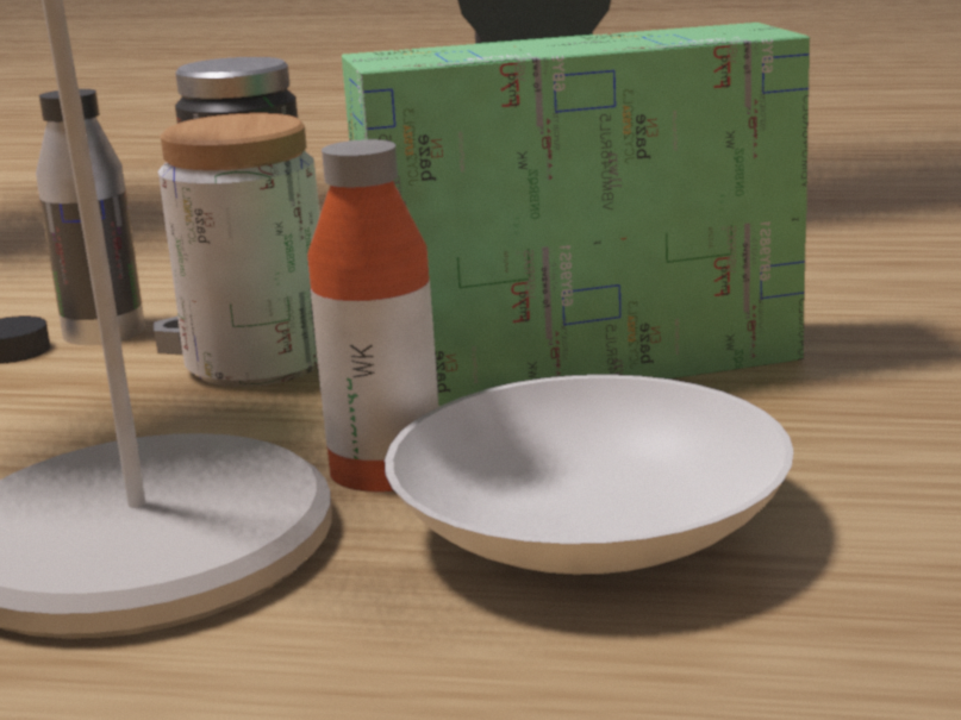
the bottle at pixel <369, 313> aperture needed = 4.8 cm
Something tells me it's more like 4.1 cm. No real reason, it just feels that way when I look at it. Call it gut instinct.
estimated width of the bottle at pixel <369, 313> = 4.8 cm
